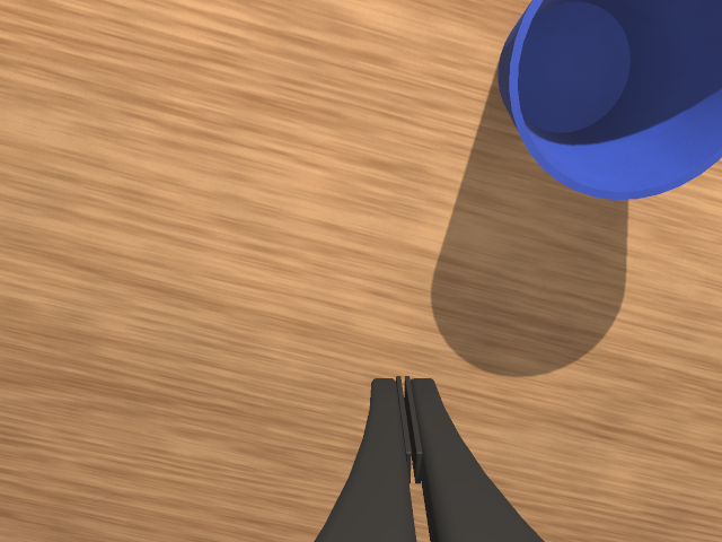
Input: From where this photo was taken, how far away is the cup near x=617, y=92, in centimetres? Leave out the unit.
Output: 27.3
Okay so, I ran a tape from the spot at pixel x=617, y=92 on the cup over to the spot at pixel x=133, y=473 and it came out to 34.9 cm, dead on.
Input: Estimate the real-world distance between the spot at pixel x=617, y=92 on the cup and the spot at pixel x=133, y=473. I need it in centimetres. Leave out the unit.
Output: 34.9
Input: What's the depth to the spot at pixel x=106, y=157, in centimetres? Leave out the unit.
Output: 29.3
